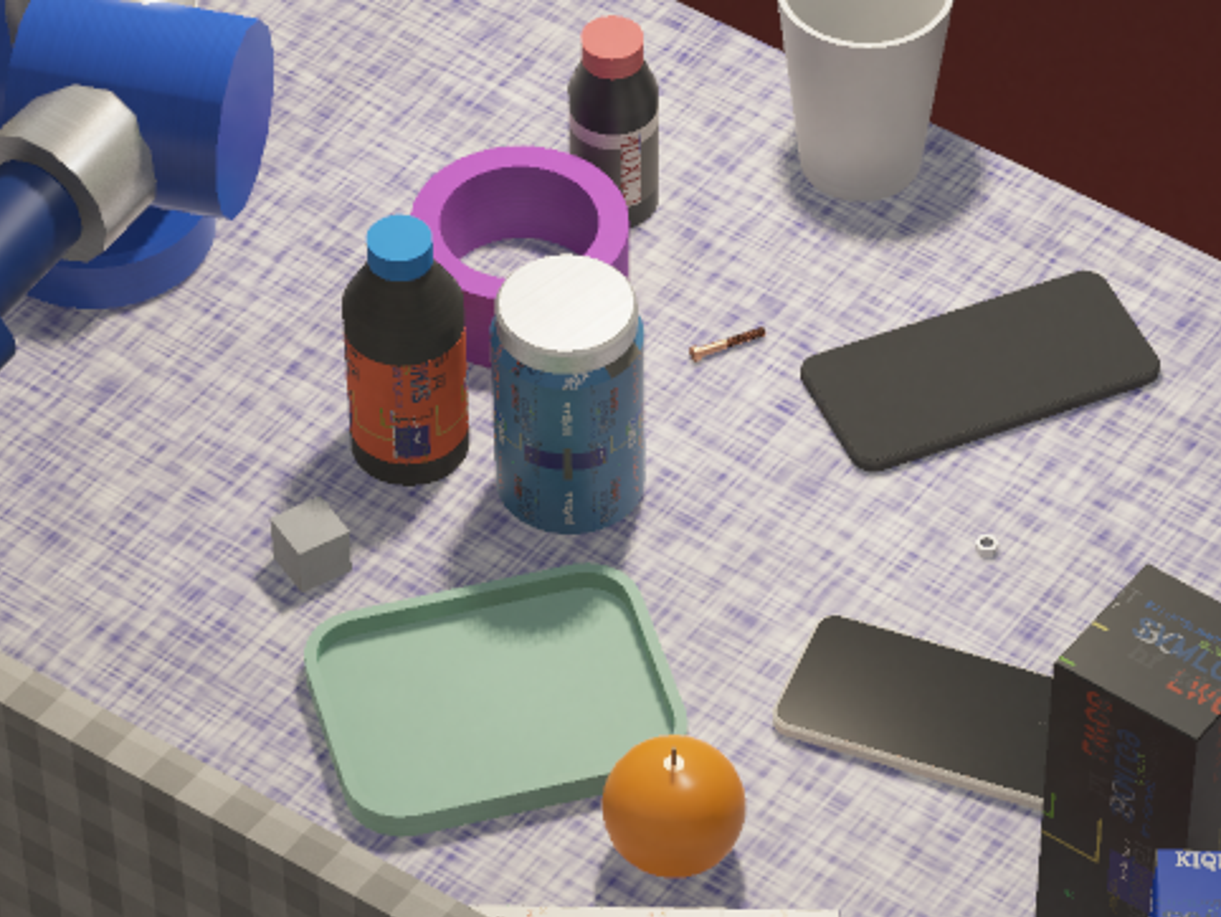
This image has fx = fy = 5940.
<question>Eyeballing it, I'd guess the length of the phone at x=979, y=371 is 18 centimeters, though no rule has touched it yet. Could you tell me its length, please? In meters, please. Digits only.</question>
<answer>0.16</answer>
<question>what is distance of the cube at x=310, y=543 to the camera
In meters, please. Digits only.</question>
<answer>2.72</answer>
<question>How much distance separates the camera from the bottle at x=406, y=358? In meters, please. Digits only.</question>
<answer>2.72</answer>
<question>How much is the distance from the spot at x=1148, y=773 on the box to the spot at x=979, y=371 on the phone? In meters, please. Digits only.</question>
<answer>0.43</answer>
